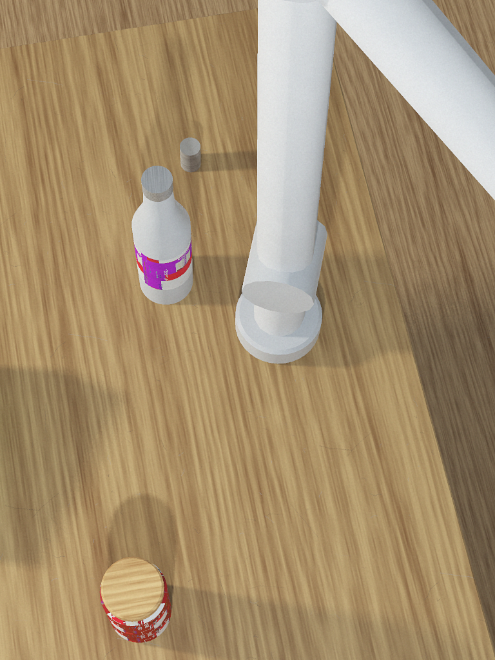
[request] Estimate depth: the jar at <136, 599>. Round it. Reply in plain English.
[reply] I'd say 114 centimetres.
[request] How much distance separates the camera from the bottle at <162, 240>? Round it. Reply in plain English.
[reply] Approximately 125 centimetres.
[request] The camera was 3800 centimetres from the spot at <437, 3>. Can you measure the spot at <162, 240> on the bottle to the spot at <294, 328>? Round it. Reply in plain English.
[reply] It comes to 18 centimetres.
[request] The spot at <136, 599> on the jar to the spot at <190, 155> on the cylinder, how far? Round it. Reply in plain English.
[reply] I'd say 53 centimetres.
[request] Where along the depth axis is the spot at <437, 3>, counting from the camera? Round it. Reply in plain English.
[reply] It looks closer to 265 centimetres, so I'd double-check that 3800 centimetres.
